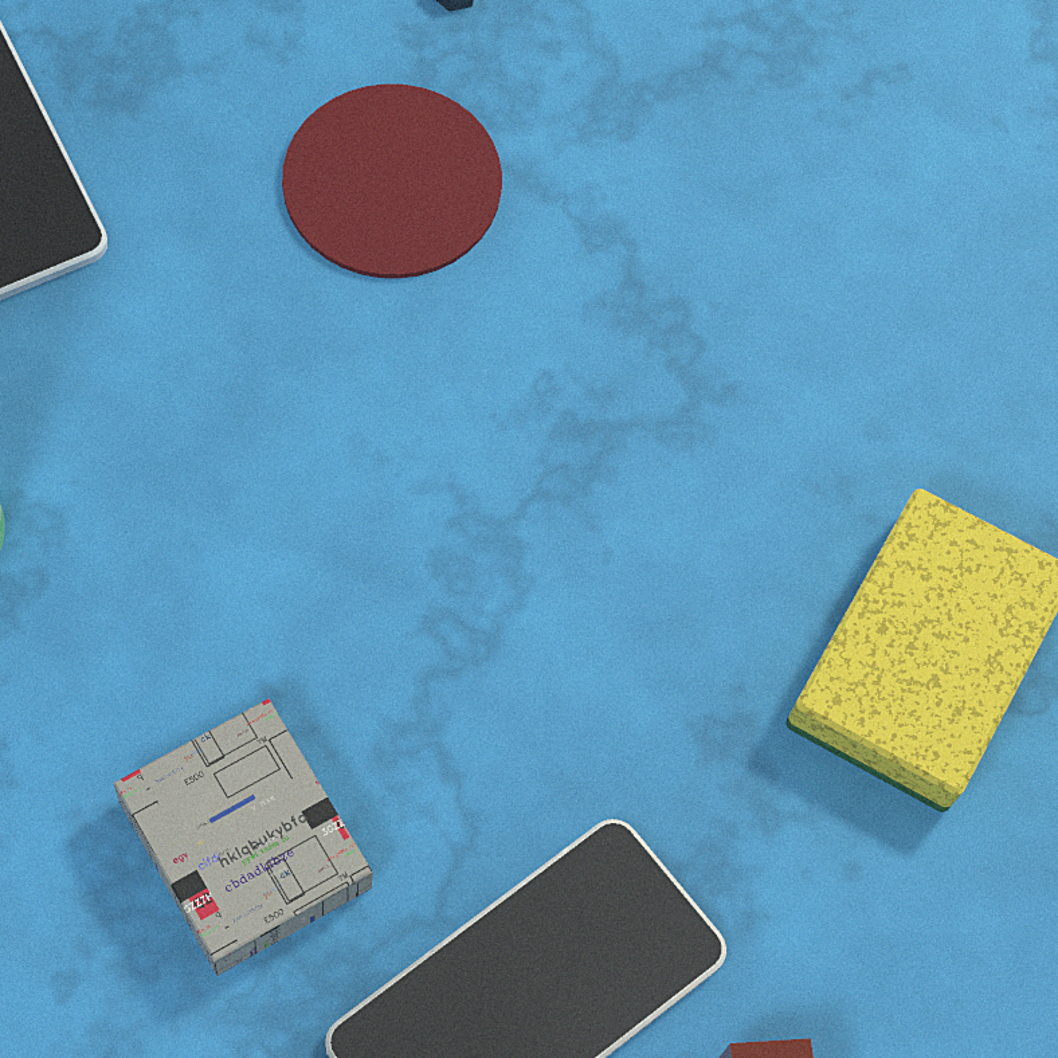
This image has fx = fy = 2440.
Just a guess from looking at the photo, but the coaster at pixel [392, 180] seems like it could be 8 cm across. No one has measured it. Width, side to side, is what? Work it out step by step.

Depth ≈ 109.5 cm
Endpoints: (282, 174), (501, 187)
Apparent size = √((501 - 282)² + (187 - 174)²) = 219 px
Real size = depth · apparent size / focal length = 109.5 · 219 / 2440 = 9.8 cm
